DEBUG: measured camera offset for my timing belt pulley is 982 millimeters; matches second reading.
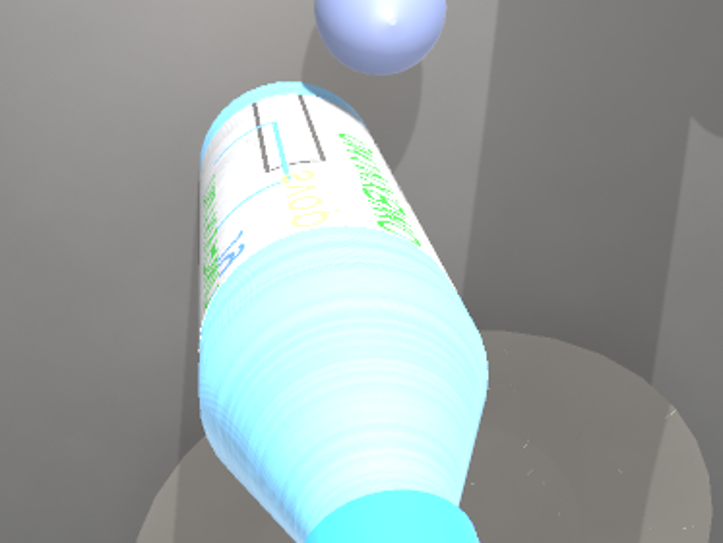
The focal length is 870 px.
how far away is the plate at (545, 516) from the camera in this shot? ~393 millimeters
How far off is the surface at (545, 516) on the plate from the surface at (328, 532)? ~283 millimeters
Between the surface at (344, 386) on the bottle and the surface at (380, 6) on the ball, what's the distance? ~130 millimeters
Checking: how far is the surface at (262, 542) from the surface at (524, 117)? ~208 millimeters
